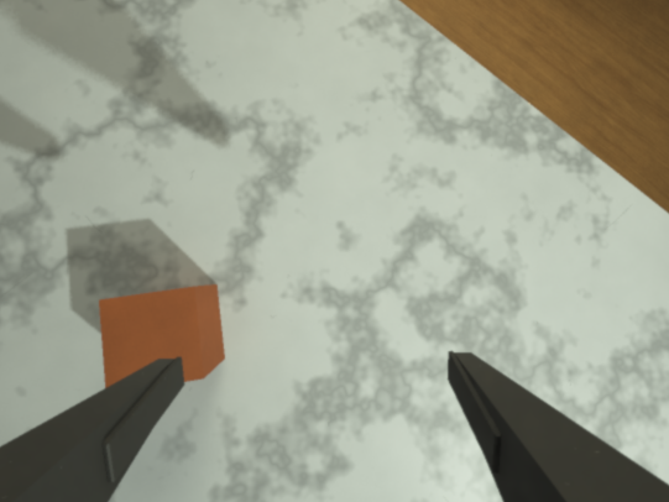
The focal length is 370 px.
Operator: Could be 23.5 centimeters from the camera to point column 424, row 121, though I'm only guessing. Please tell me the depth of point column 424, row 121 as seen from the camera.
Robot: 24.2 centimeters
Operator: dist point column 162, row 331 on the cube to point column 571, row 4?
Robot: 171.8 centimeters
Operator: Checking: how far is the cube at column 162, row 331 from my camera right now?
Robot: 18.2 centimeters
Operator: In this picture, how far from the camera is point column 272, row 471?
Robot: 22.3 centimeters
